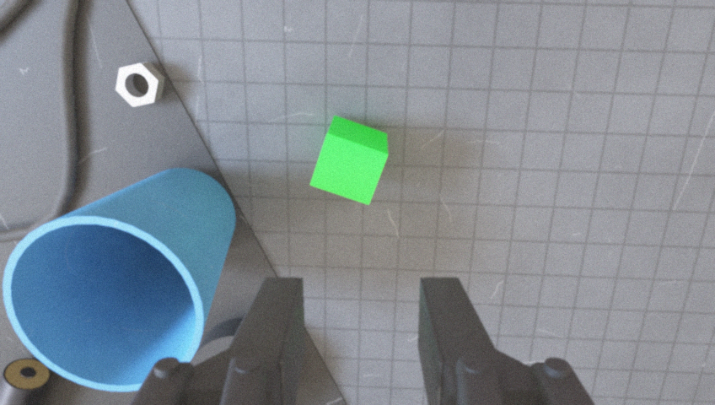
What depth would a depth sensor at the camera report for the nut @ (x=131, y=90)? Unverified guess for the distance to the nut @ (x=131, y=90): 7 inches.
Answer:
11 inches
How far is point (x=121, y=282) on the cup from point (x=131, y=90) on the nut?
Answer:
3.8 inches
